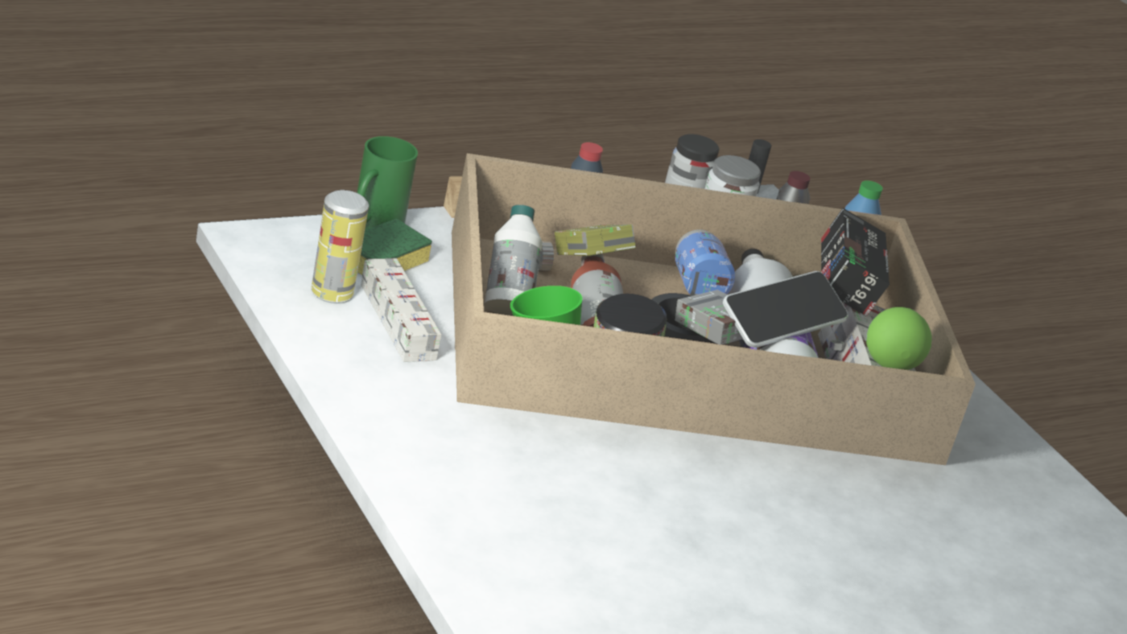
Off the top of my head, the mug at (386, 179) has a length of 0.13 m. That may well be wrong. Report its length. About 0.12 m.
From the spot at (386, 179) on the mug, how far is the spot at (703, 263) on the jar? The distance is about 0.42 m.
